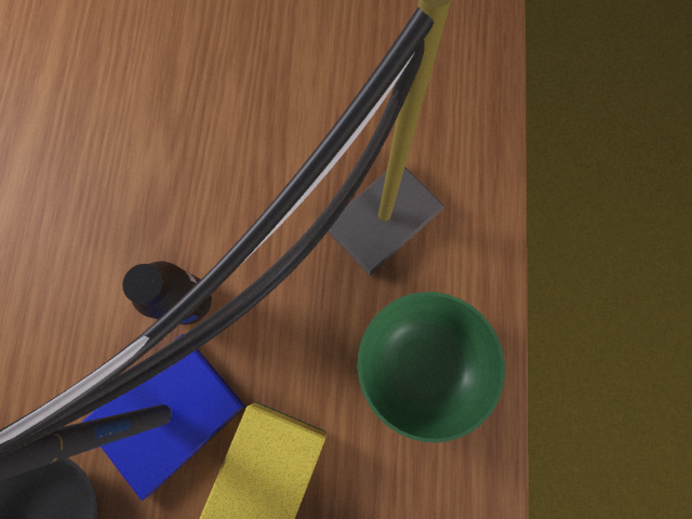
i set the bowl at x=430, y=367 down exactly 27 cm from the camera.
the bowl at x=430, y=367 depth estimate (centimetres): 27
